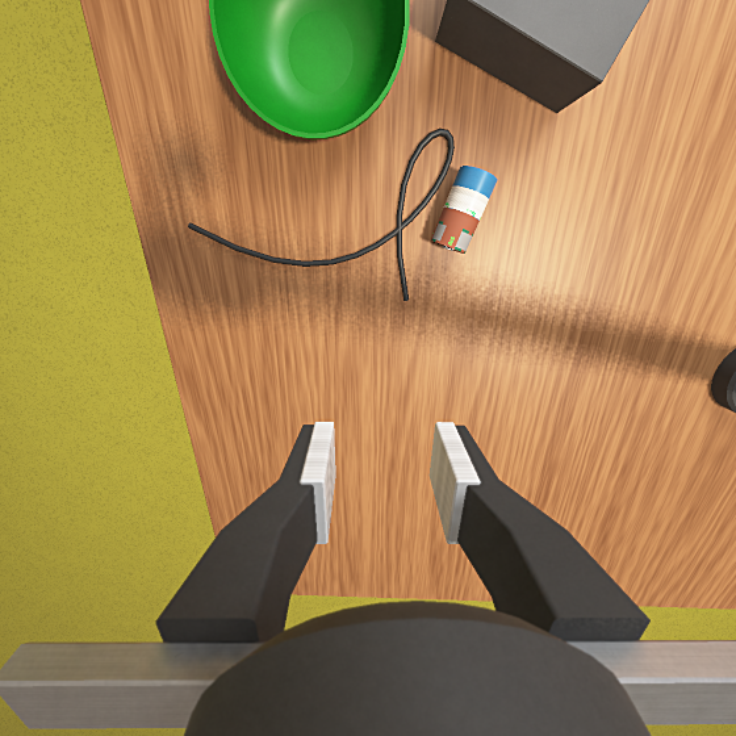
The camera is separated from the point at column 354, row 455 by 0.401 meters.
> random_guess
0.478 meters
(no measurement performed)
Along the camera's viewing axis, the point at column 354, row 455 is 0.401 meters out.
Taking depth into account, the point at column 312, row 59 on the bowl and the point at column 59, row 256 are 1.133 meters apart.
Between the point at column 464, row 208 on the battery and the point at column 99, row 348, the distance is 1.269 meters.
